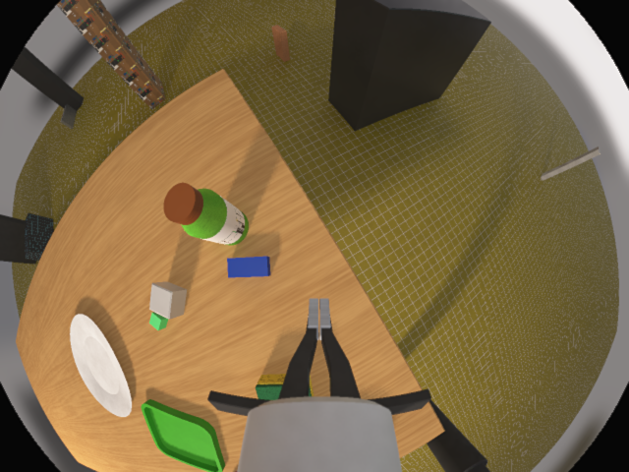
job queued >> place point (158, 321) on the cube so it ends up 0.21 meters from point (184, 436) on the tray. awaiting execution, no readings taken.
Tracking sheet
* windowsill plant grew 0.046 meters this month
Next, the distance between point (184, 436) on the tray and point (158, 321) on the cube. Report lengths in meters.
0.222 meters
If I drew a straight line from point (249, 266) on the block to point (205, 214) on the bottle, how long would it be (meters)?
0.088 meters
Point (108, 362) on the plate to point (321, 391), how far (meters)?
0.38 meters
